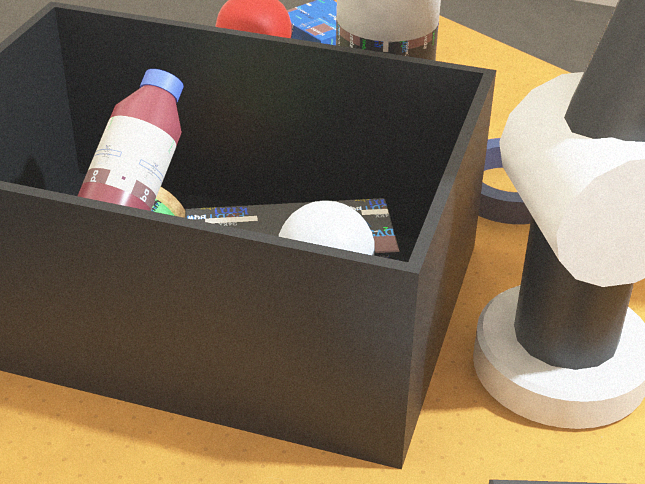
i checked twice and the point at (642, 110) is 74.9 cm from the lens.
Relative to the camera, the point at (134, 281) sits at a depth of 82.3 cm.
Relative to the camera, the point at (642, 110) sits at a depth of 74.9 cm.
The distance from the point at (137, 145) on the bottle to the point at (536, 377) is 38.3 cm.
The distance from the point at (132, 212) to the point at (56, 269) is 9.8 cm.
